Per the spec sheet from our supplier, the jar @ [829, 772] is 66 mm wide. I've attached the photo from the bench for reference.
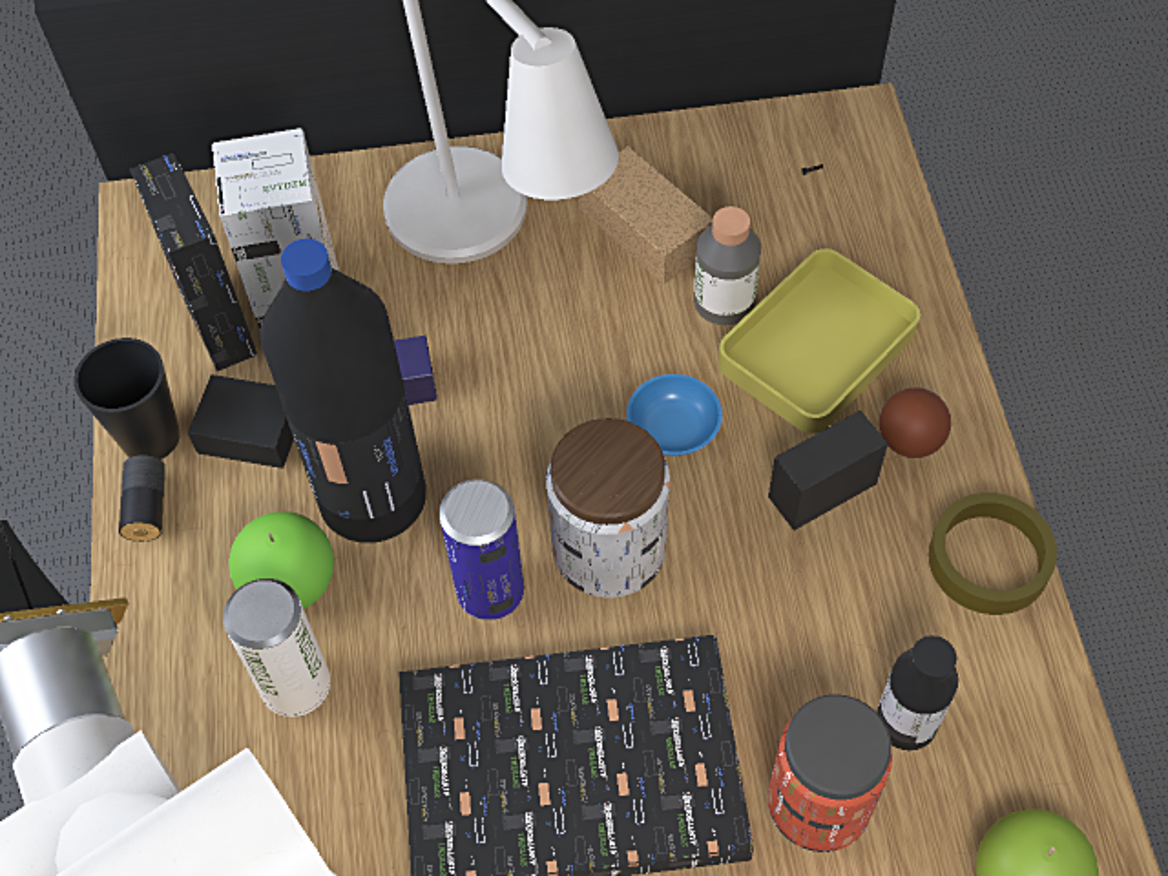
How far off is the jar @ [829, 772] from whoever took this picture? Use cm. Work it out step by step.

Physical size ~ 6.6 cm, as given
Edges: (777, 756), (882, 791)
Size in the image = sqrt((882 - 777)**2 + (791 - 756)**2) = 111 px
Focal length ~ 1560 px
Distance = focal length * physical size / size in the image = 1560 * 6.6 / 111 = 92.8 cm
